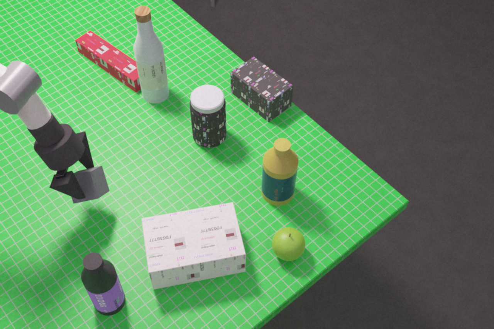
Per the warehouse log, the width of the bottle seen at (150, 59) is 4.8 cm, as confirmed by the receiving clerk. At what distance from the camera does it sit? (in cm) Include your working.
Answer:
True size ≈ 4.8 cm (from the question)
Opposite edges: (135, 57), (163, 51)
Size in the image = √((163 - 135)² + (57 - 51)²) = 29 px
Focal length ≈ 590 px
Distance = focal length × true size / size in the image = 590 × 4.8 / 29 = 97.7 cm
